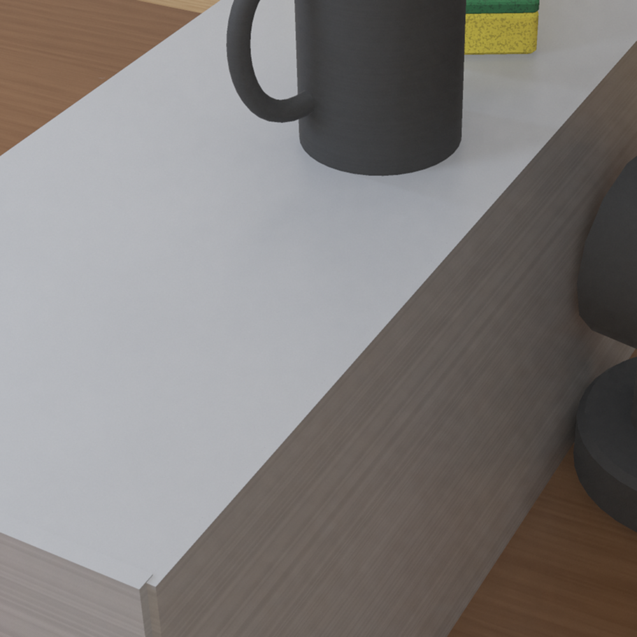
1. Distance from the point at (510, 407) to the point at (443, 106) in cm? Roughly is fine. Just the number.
17
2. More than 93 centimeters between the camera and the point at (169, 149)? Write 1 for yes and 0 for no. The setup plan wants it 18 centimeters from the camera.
0
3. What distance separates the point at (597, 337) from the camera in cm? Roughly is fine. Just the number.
87
